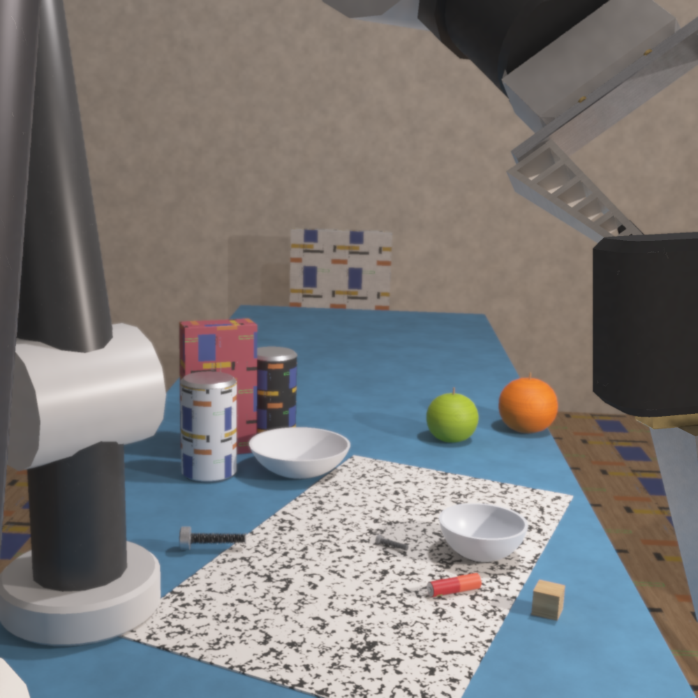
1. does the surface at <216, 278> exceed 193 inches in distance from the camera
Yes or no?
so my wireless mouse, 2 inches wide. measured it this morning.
No.
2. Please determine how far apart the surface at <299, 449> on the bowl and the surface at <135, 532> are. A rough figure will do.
11 inches.
